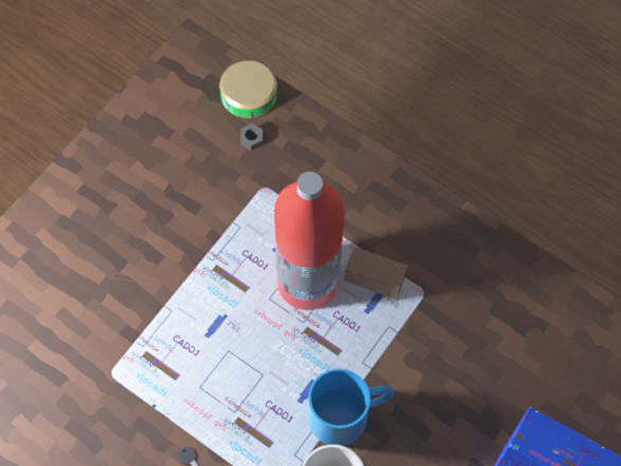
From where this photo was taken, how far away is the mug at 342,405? 1.65 metres
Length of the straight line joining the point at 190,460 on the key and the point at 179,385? 0.11 metres
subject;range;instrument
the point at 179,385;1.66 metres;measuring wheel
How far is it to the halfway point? 0.83 metres
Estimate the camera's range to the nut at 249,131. 1.81 metres
